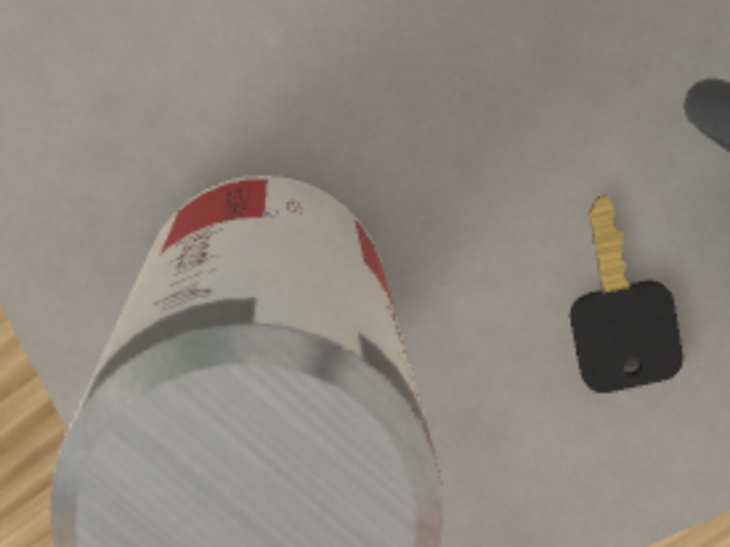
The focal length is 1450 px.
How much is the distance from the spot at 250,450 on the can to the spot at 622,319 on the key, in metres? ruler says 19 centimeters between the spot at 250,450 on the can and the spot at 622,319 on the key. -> 0.19 m
